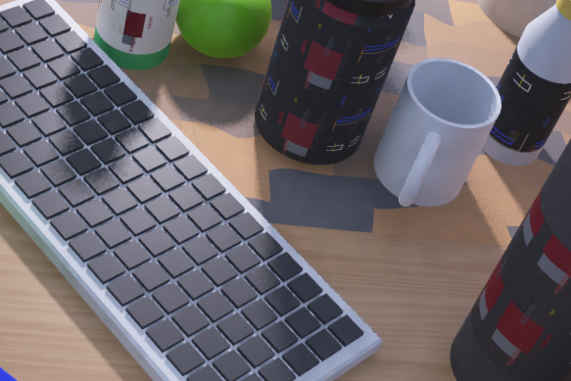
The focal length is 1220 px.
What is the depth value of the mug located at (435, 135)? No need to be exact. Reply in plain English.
I'd say 31 in.

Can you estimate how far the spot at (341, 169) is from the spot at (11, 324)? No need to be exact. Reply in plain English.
Estimated: 10 in.

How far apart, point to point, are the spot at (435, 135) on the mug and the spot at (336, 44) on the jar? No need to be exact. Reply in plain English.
approx 4 in

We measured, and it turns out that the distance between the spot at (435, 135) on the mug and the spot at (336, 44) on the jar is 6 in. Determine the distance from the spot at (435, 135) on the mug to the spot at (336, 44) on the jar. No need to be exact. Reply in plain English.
According to the information above, 6 in.

